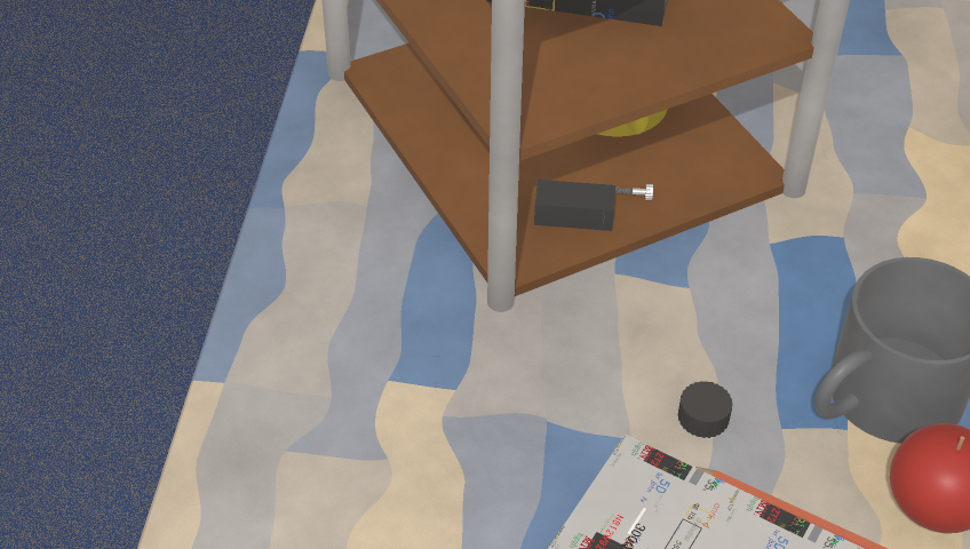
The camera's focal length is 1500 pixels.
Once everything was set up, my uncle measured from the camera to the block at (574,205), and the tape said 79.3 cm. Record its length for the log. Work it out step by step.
Distance from the camera = 79.3 cm (as stated)
Endpoints: (535, 202), (614, 208)
Span in the image = sqrt((614 - 535)^2 + (208 - 202)^2) = 79 px
Real span = distance from the camera * span in the image / focal length = 79.3 * 79 / 1500 = 4.2 cm
